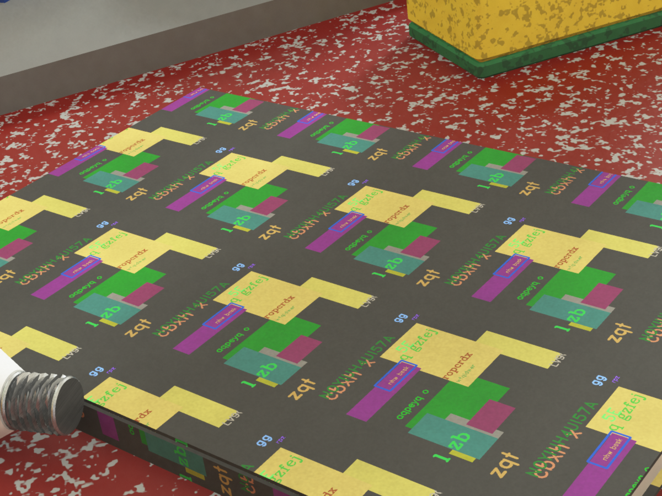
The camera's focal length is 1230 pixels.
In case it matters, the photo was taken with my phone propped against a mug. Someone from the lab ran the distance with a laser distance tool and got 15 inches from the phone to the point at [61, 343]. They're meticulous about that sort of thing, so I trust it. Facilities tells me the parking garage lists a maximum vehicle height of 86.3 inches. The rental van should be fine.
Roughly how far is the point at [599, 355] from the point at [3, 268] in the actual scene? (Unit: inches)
8.2 inches.
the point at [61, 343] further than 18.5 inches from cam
No.
